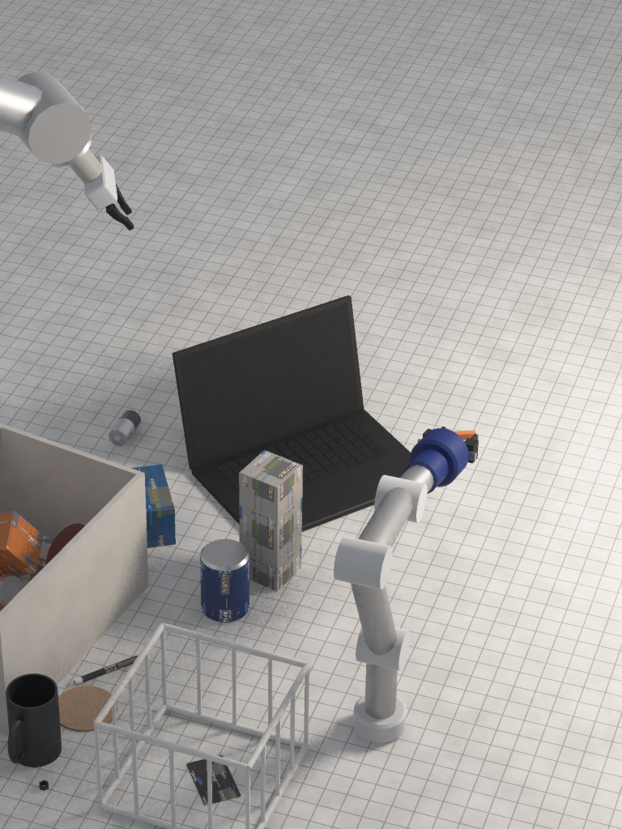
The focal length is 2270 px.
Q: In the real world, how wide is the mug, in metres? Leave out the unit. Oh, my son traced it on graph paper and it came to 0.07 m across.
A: 0.07
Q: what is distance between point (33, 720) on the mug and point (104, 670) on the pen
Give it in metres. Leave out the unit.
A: 0.22
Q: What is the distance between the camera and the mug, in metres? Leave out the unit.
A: 3.12
